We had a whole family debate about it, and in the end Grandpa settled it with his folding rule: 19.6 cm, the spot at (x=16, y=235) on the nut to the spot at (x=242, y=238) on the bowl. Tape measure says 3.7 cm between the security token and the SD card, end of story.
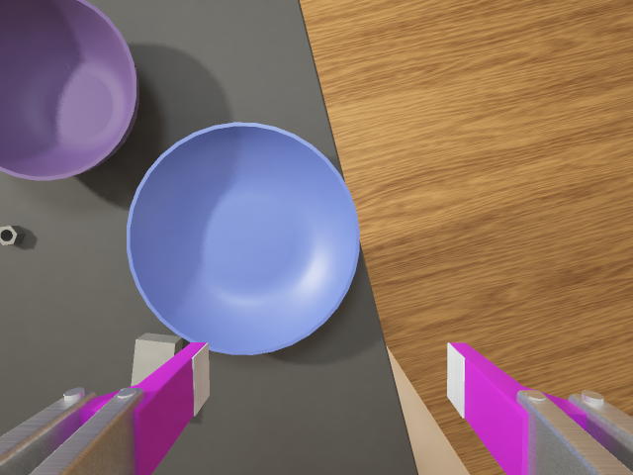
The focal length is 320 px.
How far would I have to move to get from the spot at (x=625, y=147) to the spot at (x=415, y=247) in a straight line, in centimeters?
91.7 cm
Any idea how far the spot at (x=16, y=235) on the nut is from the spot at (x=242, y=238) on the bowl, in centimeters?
19.6 cm
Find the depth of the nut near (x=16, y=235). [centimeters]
27.5 cm
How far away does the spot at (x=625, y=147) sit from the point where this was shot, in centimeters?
124.4 cm
